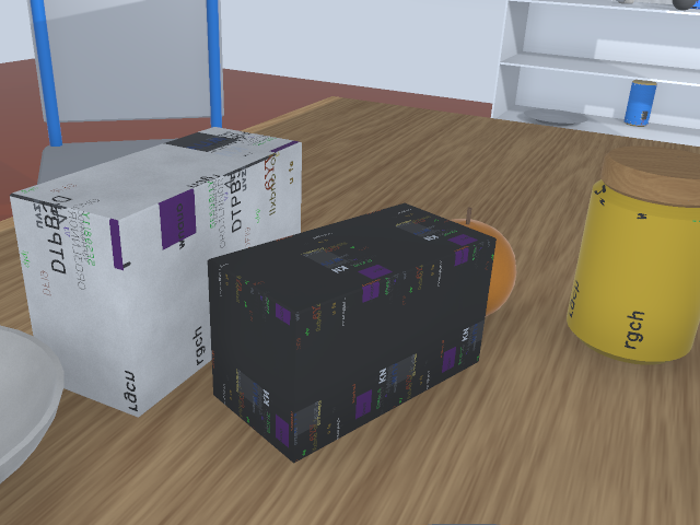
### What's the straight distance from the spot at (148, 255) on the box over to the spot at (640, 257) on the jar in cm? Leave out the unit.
24.7

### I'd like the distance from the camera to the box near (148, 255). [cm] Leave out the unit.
30.7

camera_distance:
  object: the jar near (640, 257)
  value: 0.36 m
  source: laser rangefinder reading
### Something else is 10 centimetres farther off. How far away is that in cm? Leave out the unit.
46

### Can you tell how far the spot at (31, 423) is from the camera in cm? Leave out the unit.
29.7

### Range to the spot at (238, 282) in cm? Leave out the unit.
29.7

